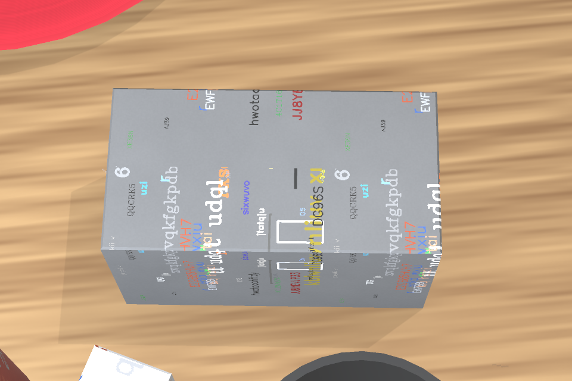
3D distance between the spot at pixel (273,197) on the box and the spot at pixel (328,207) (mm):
20
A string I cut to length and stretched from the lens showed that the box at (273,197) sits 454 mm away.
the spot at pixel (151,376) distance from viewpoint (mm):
448
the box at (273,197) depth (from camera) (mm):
454
